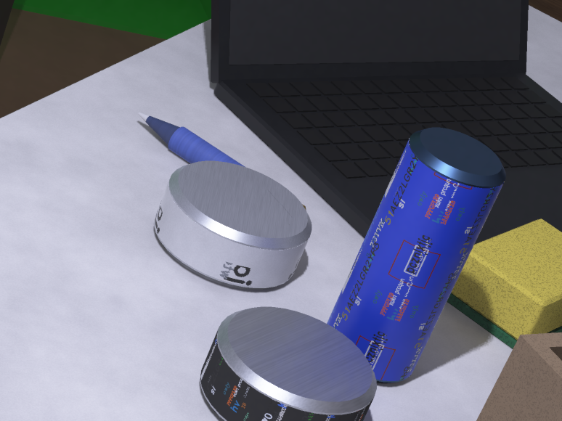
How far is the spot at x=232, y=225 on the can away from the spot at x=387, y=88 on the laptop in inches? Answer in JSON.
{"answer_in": 12.6}
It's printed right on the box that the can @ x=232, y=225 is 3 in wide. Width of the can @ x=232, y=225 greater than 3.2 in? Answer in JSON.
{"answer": false}
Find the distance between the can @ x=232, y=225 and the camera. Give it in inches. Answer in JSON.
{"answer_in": 38}
